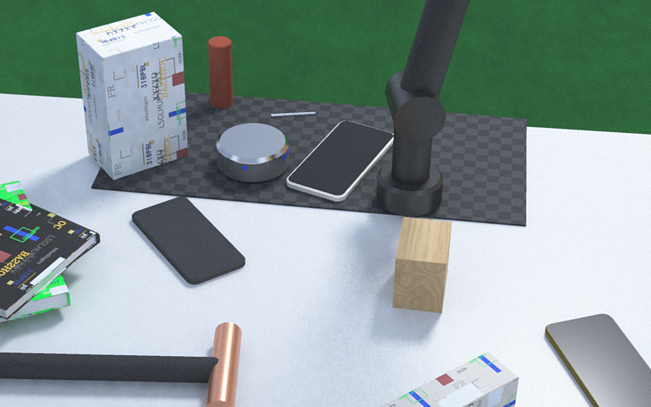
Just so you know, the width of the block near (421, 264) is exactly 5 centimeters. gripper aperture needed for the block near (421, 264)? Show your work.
Actual span ~ 5.0 cm (given)
There's nothing to calculate: the width is 5.0 cm.
